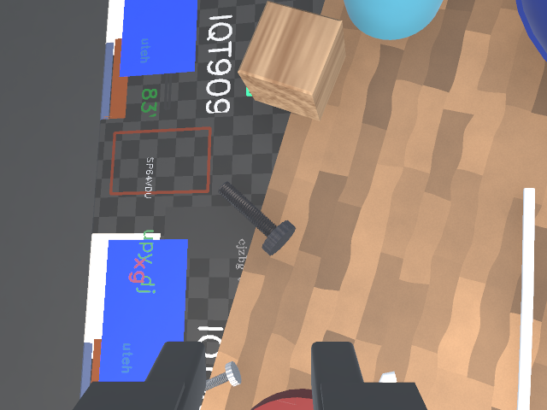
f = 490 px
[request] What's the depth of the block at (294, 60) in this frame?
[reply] 0.282 metres
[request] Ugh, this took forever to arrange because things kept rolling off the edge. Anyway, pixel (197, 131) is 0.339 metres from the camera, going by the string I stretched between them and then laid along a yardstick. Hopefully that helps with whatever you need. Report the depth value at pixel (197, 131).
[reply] 0.339 metres
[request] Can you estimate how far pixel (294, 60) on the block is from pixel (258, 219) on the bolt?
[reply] 0.098 metres
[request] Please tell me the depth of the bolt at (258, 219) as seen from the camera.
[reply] 0.304 metres
